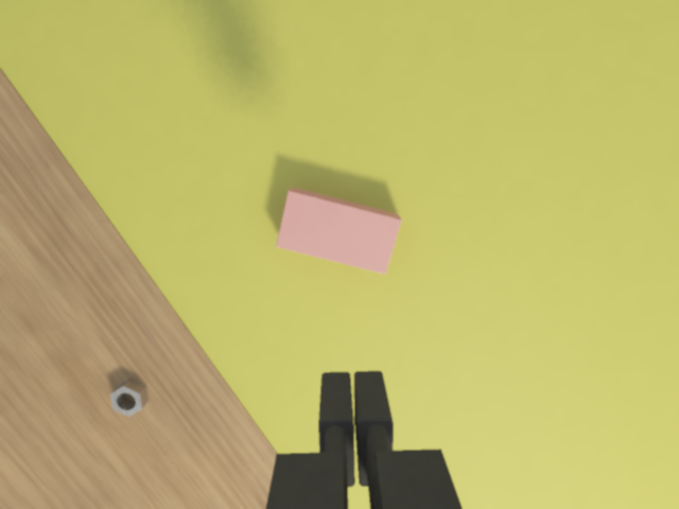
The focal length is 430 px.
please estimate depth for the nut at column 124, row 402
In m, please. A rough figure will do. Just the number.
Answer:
0.28
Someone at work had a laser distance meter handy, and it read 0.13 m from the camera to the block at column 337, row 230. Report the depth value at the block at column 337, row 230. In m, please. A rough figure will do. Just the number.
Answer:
0.13
